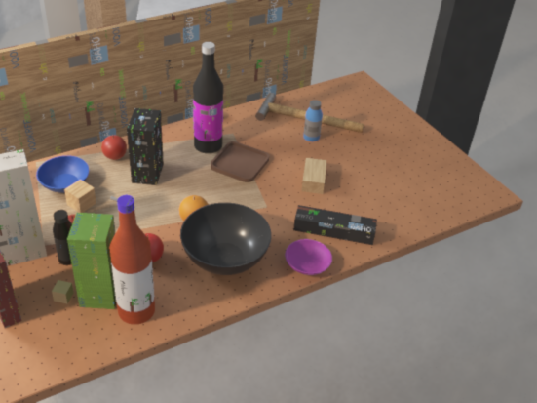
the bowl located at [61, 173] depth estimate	1.74 m
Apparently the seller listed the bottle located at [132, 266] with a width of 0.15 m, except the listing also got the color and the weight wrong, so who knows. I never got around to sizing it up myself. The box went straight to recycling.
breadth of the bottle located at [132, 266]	0.07 m
